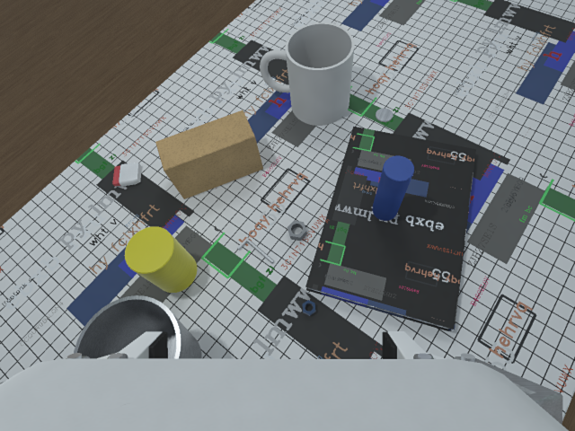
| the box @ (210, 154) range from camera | 392mm. |
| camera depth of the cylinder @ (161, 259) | 333mm. |
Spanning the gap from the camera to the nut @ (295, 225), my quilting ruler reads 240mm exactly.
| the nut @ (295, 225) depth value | 240mm. |
